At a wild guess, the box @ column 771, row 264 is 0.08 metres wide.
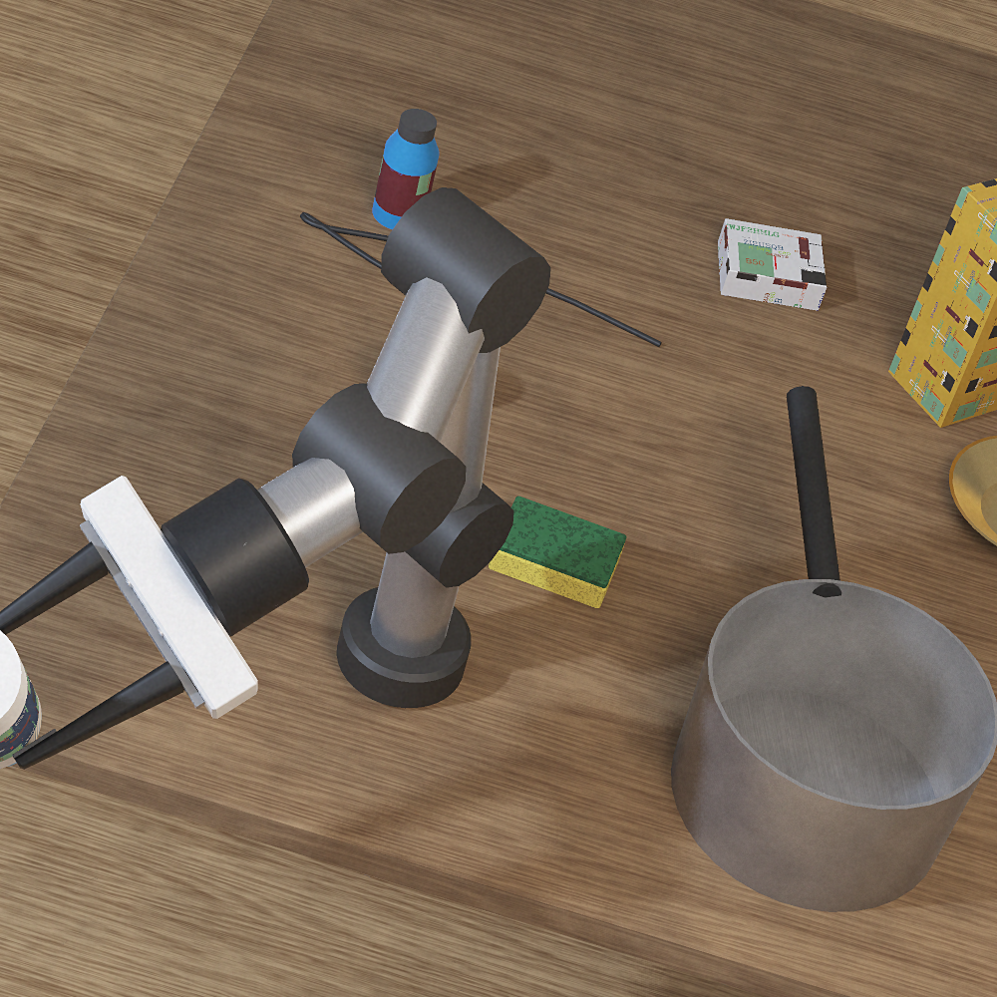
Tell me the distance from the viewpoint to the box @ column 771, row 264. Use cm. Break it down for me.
Real size ≈ 8.9 cm
Edges: (719, 256), (825, 273)
Size in the image = √((825 - 719)² + (273 - 256)²) = 107 px
Focal length ≈ 2630 px
Depth = focal length · real size / size in the image = 2630 · 8.9 / 107 = 218.8 cm
